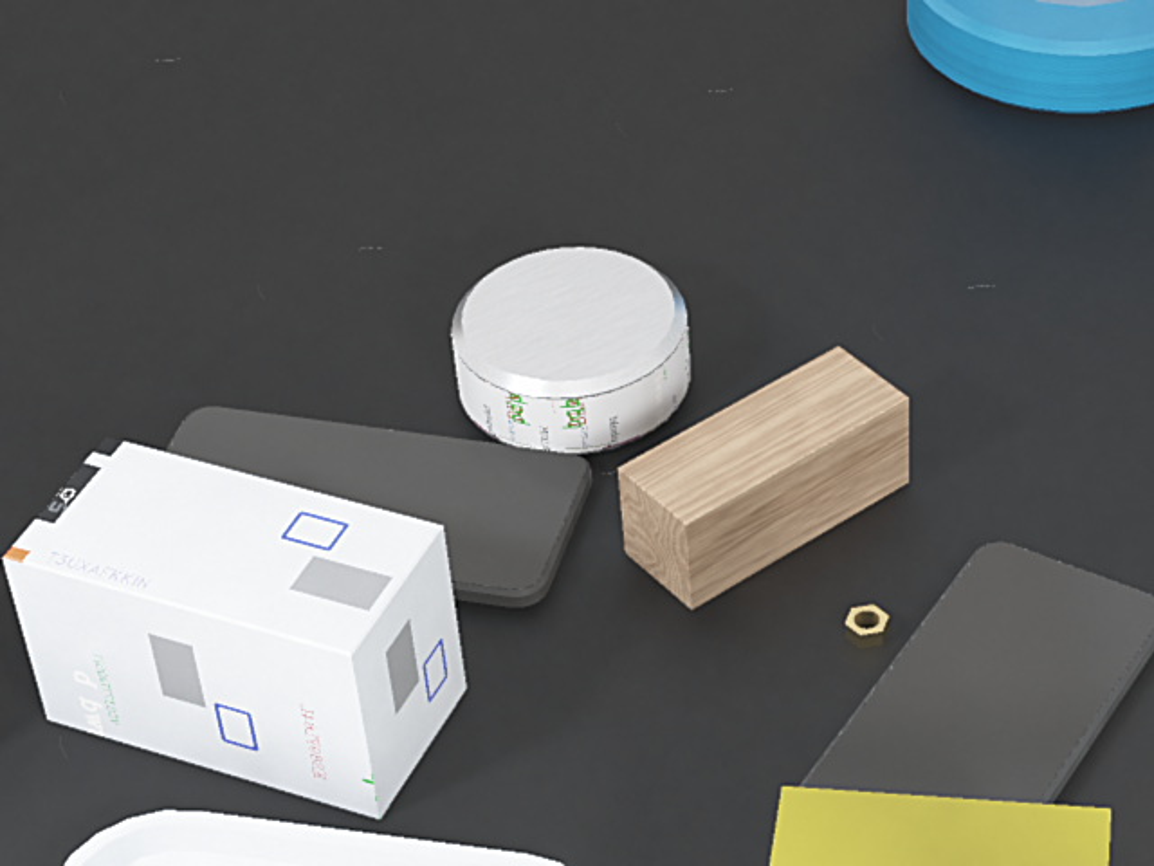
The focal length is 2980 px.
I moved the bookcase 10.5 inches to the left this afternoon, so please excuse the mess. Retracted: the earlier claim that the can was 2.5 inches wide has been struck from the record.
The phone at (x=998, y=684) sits 38 inches from the camera.
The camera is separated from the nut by 39.3 inches.
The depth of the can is 41.7 inches.
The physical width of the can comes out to 3.3 inches.
